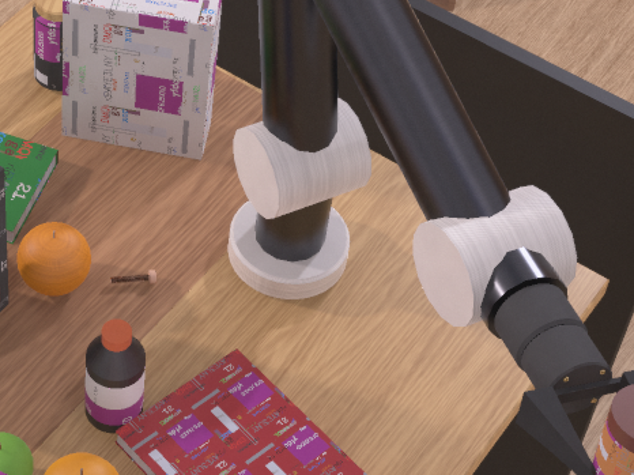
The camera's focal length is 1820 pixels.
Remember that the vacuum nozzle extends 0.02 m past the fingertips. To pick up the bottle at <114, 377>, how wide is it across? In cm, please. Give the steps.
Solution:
Depth ~ 179.1 cm
Edges: (87, 374), (144, 376)
Apparent size = sqrt((144 - 87)**2 + (376 - 374)**2) = 57 px
Real size = depth * apparent size / focal length = 179.1 * 57 / 1820 = 5.6 cm
